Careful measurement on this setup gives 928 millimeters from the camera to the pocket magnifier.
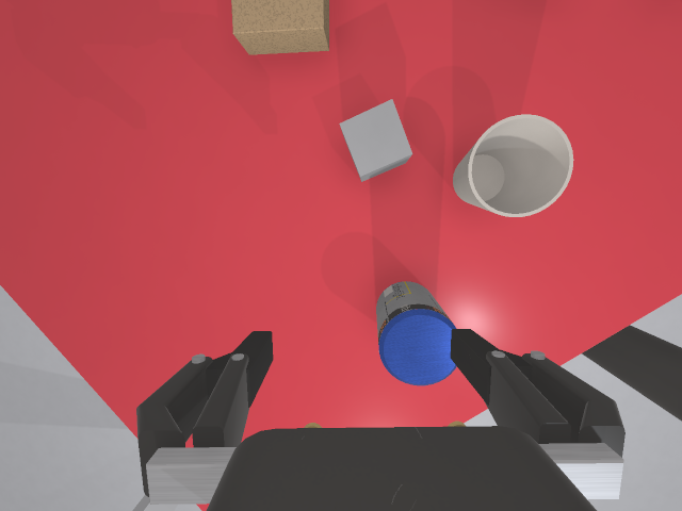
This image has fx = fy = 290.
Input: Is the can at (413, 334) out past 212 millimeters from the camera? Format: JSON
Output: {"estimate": true}
